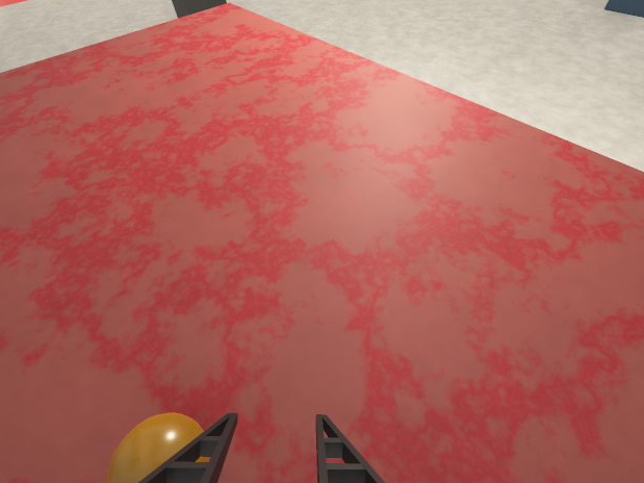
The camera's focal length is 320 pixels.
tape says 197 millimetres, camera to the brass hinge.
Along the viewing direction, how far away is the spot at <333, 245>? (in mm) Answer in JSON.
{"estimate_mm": 247}

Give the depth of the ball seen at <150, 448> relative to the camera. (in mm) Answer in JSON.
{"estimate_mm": 134}

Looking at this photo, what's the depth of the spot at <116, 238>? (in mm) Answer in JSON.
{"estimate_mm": 263}

